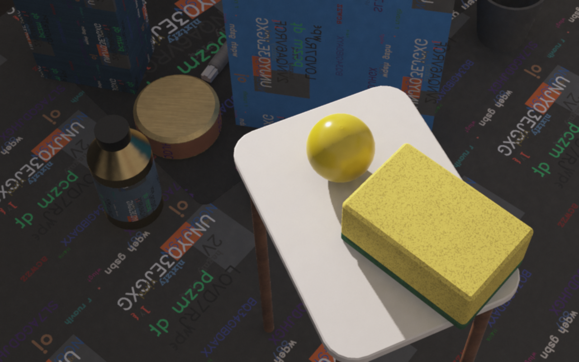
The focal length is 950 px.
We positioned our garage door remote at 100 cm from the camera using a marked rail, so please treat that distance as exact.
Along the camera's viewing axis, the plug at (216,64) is 98.5 cm out.
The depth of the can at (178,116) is 92.4 cm.
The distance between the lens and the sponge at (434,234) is 53.2 cm.
